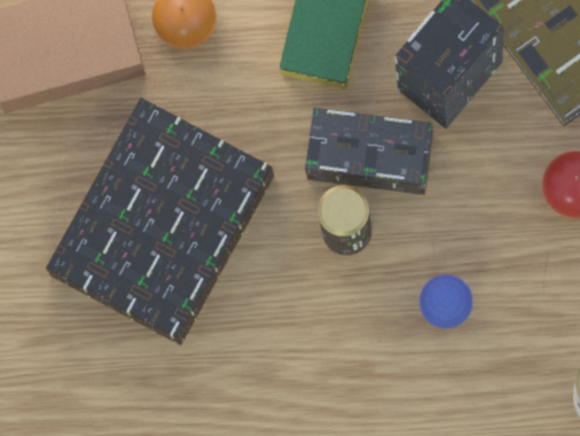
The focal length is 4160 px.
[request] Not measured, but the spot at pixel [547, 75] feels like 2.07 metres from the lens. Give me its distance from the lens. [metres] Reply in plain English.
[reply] The distance from the camera to the spot at pixel [547, 75] is 4.42 metres.
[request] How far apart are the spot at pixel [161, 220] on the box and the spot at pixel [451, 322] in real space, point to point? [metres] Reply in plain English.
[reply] The segment joining the spot at pixel [161, 220] on the box and the spot at pixel [451, 322] has a length of 0.32 metres.
